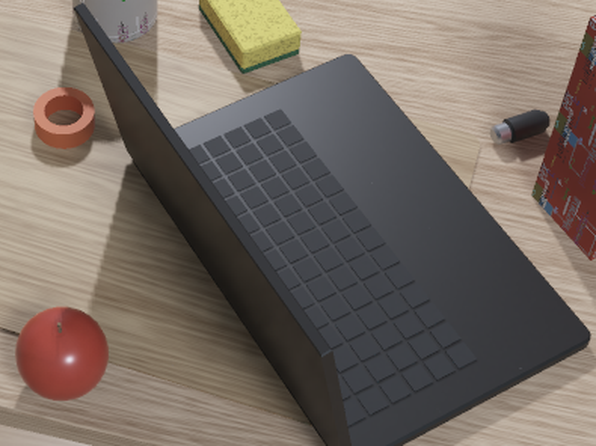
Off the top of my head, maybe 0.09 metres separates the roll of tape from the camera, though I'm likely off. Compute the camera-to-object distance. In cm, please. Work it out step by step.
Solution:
Physical span ≈ 4.9 cm
Opposite edges: (33, 118), (94, 118)
Span in the image = 94 - 33 = 61 px
Focal length ≈ 1510 px
Distance from the camera = focal length × physical span / span in the image = 1510 × 4.9 / 61 = 121.3 cm
